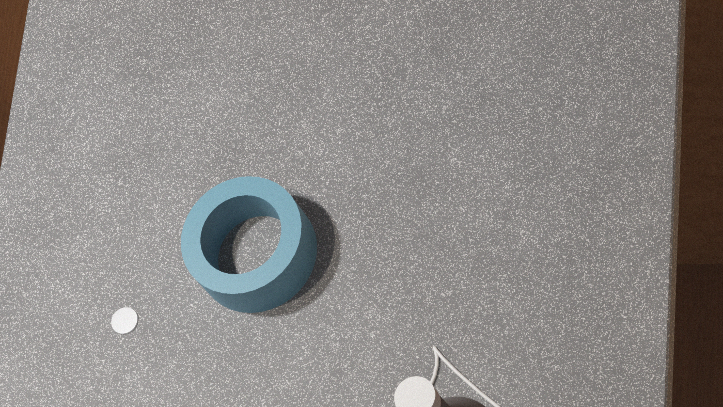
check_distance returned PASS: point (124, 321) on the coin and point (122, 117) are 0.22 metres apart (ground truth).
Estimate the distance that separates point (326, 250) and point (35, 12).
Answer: about 0.44 metres
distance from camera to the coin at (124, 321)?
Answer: about 2.02 metres
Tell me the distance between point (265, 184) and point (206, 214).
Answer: about 0.06 metres
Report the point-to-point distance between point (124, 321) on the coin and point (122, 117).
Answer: 0.22 metres
